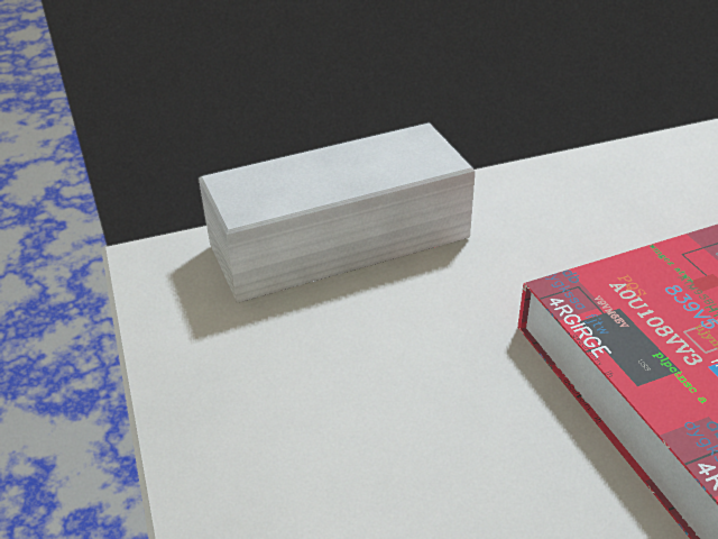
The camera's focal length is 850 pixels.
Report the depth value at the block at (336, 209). 30.3 centimetres
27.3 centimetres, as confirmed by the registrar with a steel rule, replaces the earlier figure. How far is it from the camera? 27.3 centimetres
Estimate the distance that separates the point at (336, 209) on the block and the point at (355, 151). 3.2 centimetres
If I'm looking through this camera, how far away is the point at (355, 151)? 29.6 centimetres
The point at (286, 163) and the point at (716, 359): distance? 14.9 centimetres
